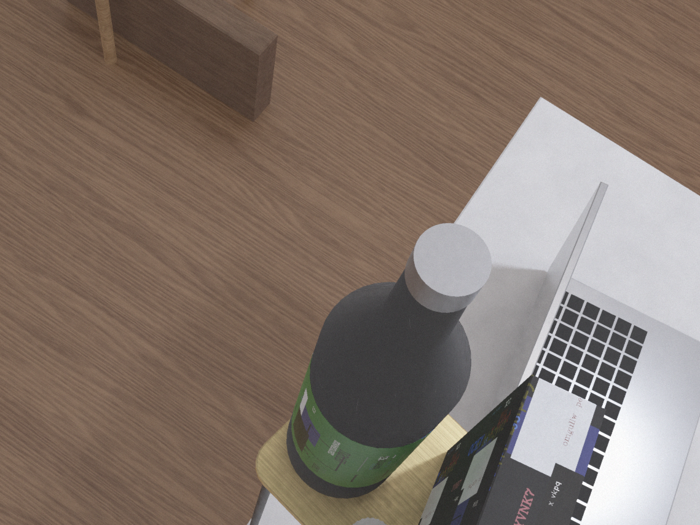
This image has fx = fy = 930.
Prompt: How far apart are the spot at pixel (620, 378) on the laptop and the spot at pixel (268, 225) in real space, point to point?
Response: approximately 118.6 cm

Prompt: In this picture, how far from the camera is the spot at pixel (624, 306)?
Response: approximately 102.1 cm

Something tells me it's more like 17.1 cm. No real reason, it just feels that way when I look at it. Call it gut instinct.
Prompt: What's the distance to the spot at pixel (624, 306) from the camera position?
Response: approximately 102.1 cm

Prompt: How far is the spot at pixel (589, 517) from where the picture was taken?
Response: approximately 92.1 cm

